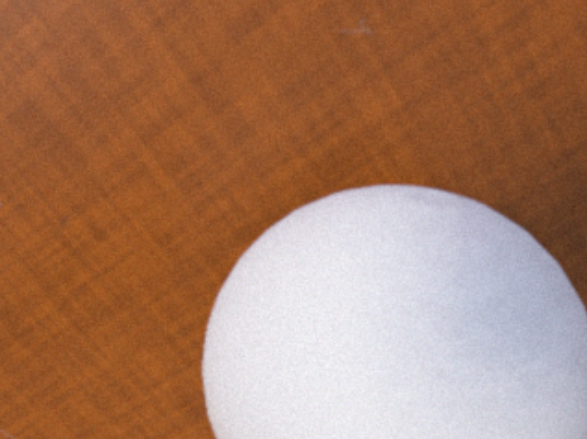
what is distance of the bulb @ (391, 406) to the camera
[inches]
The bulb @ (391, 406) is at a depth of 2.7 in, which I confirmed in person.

2.7 in.

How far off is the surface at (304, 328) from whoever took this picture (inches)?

About 2.9 in.

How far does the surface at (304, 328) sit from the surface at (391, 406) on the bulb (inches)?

About 0.5 in.

